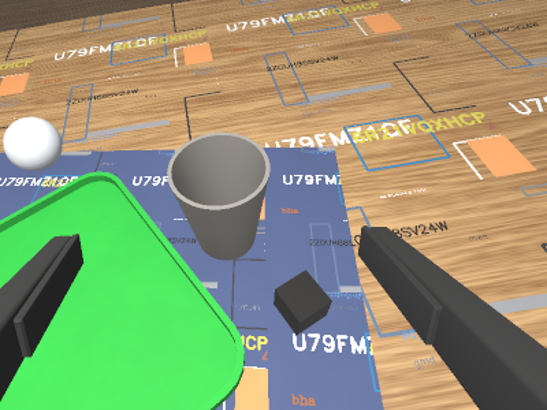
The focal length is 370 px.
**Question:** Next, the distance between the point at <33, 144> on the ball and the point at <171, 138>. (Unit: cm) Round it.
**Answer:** approximately 14 cm

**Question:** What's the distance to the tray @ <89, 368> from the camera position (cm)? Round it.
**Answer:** approximately 26 cm

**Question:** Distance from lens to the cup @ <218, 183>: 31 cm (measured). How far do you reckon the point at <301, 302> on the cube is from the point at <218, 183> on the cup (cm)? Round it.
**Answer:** approximately 12 cm

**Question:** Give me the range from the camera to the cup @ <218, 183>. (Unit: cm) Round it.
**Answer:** 31 cm

